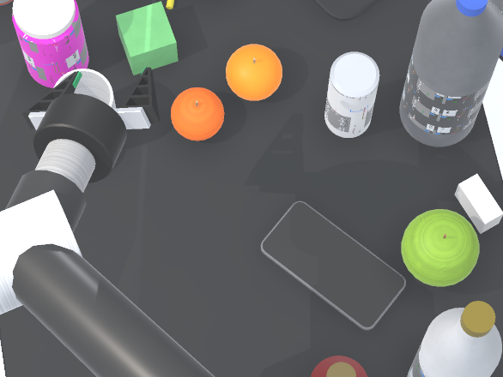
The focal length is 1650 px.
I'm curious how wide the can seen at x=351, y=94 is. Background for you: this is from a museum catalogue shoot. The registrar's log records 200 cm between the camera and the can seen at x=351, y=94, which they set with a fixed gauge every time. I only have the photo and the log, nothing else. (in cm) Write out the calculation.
Depth: about 200.0 cm (as stated)
Opposite edges: (328, 90), (374, 99)
Apparent size = sqrt((374 - 328)^2 + (99 - 90)^2) = 47 px
True size = depth * apparent size / focal length = 200.0 * 47 / 1650 = 5.7 cm
